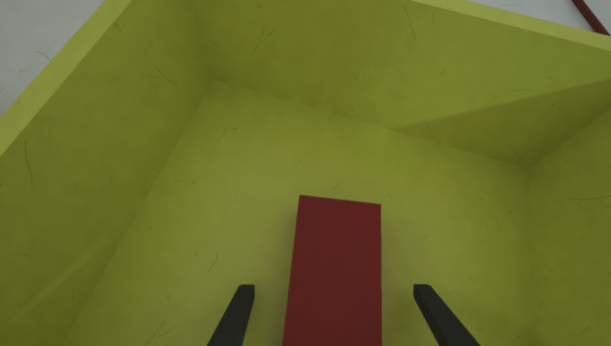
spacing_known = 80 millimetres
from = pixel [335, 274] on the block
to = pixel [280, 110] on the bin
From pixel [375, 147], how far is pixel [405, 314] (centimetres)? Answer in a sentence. Measured point to point, pixel [375, 147] and pixel [405, 314] are 6.8 cm apart.
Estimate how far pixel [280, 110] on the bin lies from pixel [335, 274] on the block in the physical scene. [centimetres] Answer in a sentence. The Euclidean distance from pixel [335, 274] on the block to pixel [280, 110] on the bin measures 8 cm.
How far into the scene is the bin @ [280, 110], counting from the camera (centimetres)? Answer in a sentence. Along the camera's viewing axis, the bin @ [280, 110] is 15.9 cm out.
